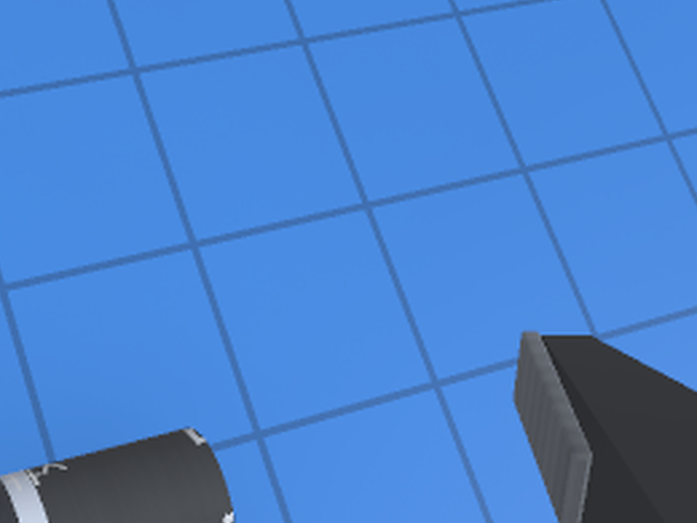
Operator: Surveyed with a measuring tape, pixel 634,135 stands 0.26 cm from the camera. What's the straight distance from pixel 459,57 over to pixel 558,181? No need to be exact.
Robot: roughly 0.03 m
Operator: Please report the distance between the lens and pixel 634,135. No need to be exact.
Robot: That 0.26 cm doesn't fit this picture. I'd estimate 0.26 m.
